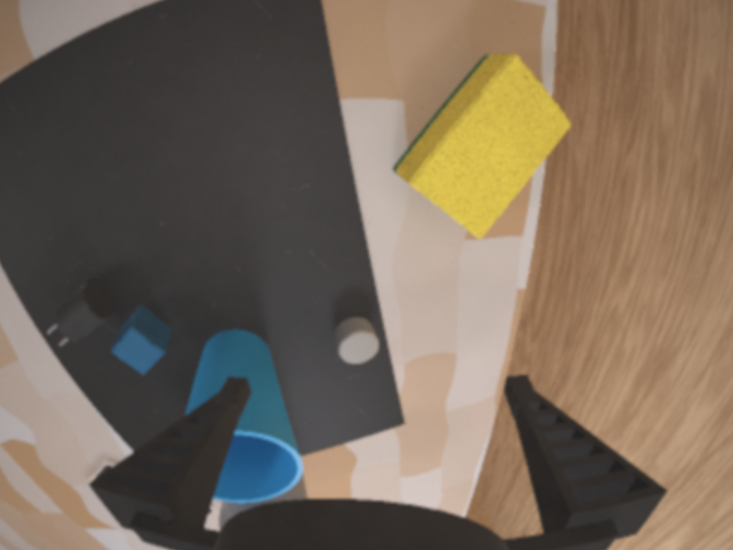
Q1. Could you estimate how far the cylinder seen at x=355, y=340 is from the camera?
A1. 11 inches

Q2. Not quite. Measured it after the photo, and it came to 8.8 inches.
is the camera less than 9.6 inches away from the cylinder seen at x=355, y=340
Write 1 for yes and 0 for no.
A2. 1

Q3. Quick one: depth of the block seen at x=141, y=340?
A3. 7.1 inches

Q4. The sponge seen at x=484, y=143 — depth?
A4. 6.7 inches

